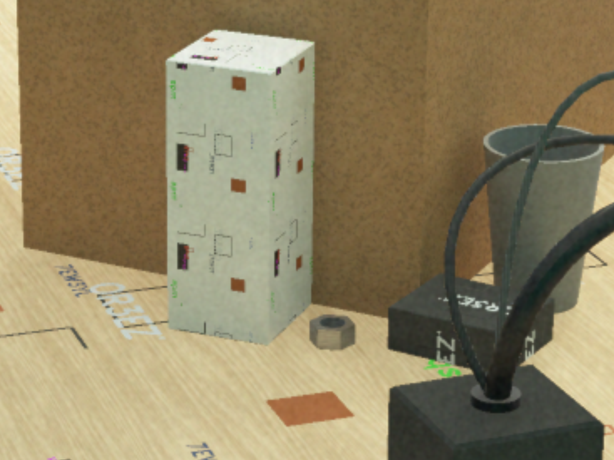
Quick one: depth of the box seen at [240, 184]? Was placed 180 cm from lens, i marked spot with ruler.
Along the camera's viewing axis, the box seen at [240, 184] is 180 cm out.

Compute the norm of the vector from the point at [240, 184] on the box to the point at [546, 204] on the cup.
As the crow flies, the point at [240, 184] on the box to the point at [546, 204] on the cup is 23.6 cm.

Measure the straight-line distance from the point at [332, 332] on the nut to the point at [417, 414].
Straight-line distance, the point at [332, 332] on the nut to the point at [417, 414]: 52.4 cm.

